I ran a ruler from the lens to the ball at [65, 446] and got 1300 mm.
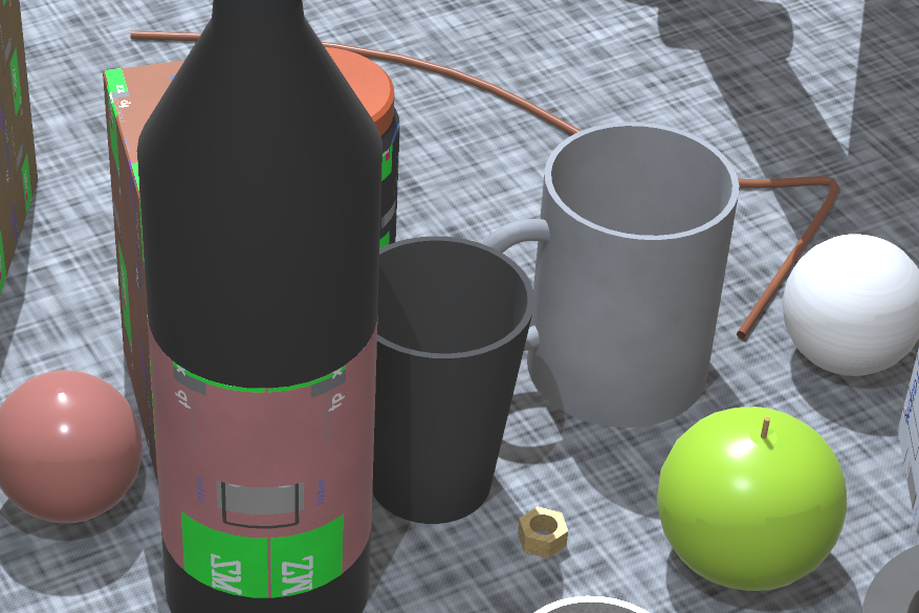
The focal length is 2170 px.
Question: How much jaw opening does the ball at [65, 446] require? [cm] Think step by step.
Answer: Depth ≈ 130.0 cm (as stated)
Edges: (11, 500), (118, 393)
Size in the image = √((118 − 11)² + (500 − 393)²) = 151 px
True size = depth × size in the image / focal length = 130.0 × 151 / 2170 = 9.0 cm
